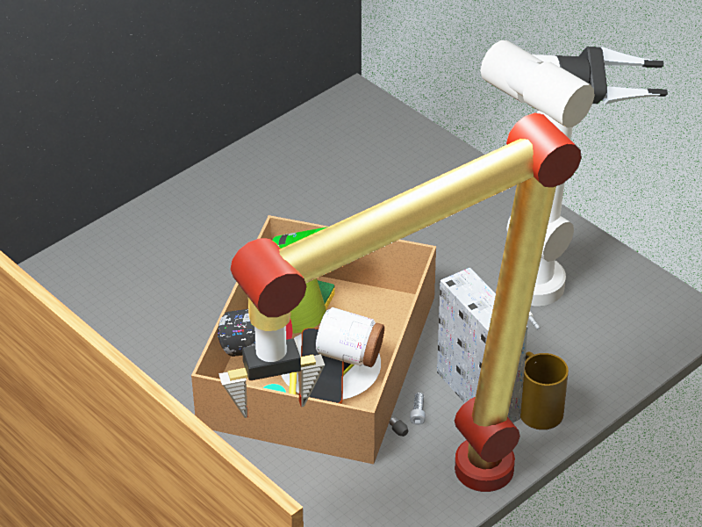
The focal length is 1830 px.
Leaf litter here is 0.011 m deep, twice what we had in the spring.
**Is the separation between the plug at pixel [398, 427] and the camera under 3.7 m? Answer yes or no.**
Yes

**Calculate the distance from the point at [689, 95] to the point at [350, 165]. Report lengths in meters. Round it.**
1.9

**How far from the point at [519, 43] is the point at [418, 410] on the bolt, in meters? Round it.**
2.5

